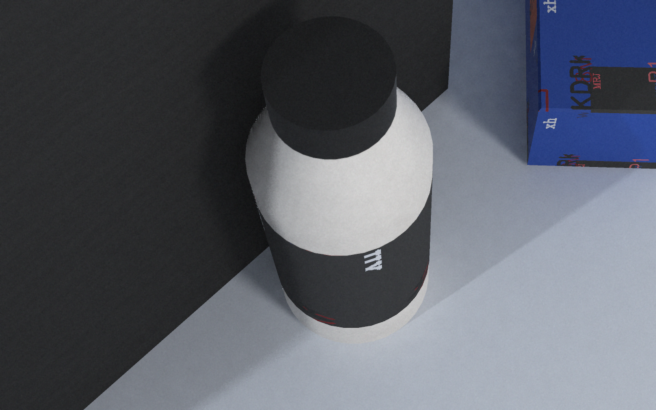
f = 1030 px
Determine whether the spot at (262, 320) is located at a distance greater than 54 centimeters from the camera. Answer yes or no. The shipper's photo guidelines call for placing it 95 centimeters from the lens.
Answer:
no
